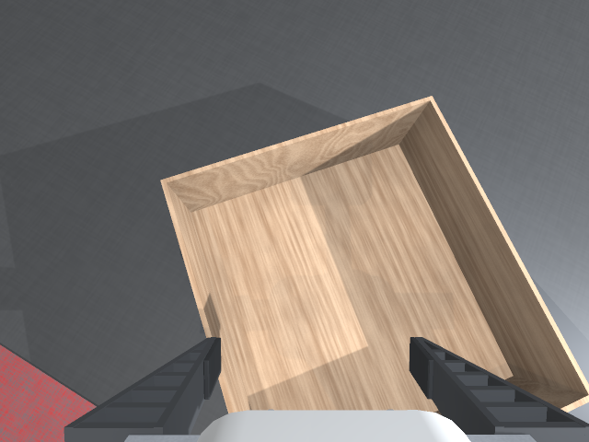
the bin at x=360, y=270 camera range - 262 millimeters
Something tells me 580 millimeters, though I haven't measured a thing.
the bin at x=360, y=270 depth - 262 millimeters
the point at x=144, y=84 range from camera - 300 millimeters
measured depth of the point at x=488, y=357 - 249 millimeters
